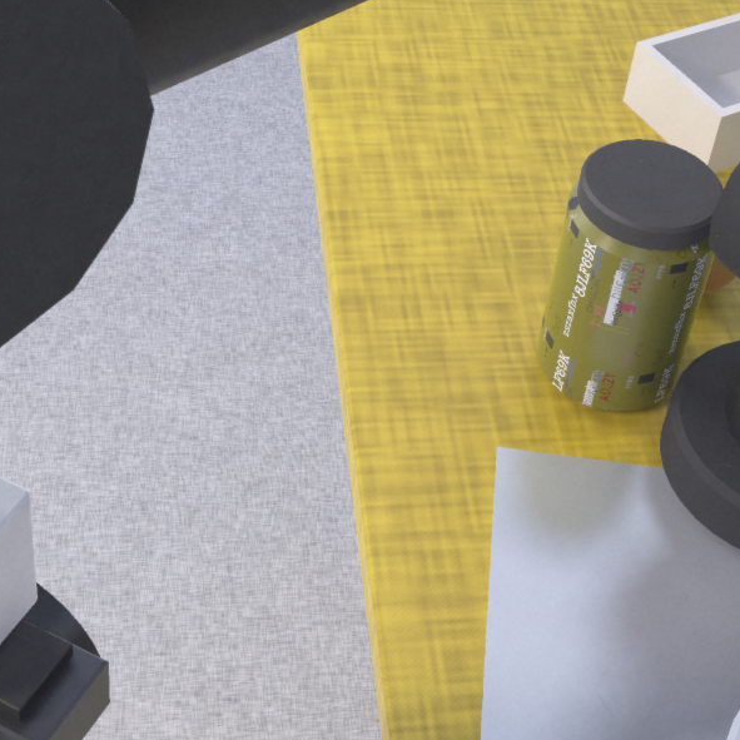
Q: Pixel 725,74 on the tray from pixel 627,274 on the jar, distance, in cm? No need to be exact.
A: 36 cm
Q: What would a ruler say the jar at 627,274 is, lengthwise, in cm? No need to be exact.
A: 15 cm
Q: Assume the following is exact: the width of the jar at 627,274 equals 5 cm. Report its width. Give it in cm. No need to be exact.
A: 5 cm
